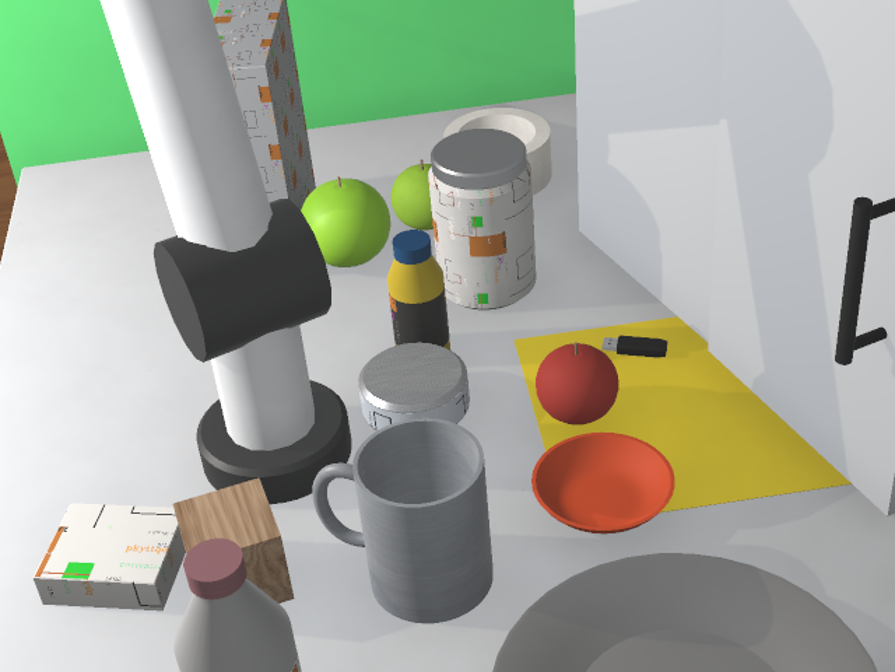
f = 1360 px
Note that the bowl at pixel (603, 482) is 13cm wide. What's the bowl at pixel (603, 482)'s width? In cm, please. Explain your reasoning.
Actual size = 13.0 cm (from the question)
No estimate is needed, so the answer is 13.0 cm.
